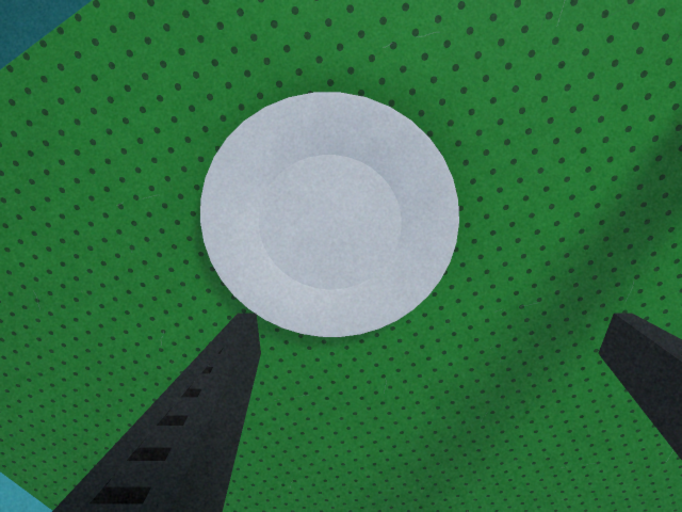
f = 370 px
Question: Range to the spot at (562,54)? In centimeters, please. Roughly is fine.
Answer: 28 cm

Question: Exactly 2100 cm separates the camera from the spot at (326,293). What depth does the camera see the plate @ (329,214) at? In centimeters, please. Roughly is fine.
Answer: 33 cm

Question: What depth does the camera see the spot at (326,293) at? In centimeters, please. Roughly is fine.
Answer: 2100 cm can't be right. It looks like about 36 cm.

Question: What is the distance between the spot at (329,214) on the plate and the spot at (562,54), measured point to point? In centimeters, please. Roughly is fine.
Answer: 22 cm

